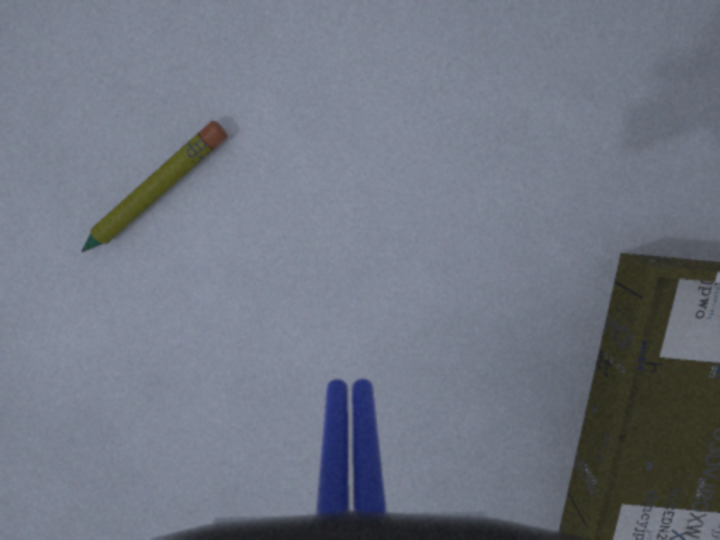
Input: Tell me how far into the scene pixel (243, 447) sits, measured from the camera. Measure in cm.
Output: 30.2
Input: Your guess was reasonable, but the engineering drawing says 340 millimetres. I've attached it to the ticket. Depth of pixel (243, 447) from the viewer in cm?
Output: 34
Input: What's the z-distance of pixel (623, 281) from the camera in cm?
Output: 29.6
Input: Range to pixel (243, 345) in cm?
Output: 32.2
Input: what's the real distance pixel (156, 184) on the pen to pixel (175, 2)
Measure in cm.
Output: 9.8
